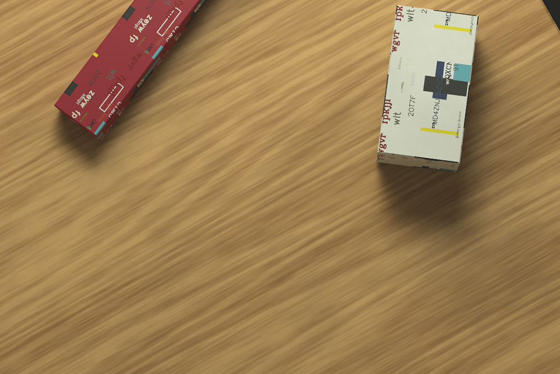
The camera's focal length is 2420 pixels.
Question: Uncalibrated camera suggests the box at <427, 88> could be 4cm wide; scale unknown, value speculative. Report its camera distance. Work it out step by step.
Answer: True size ≈ 6.4 cm
Edge pixels: (386, 83), (468, 94)
Size in pixels = √((468 - 386)² + (94 - 83)²) = 83 px
Distance = focal length · true size / size in pixels = 2420 · 6.4 / 83 = 186.6 cm
